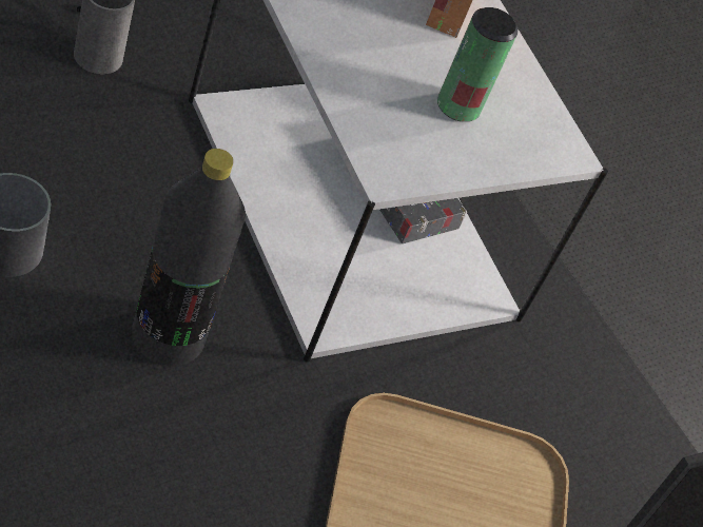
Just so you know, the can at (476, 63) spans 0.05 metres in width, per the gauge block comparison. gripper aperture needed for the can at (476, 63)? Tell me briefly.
0.05 metres
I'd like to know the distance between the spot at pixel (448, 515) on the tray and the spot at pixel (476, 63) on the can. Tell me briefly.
I get 0.5 metres.
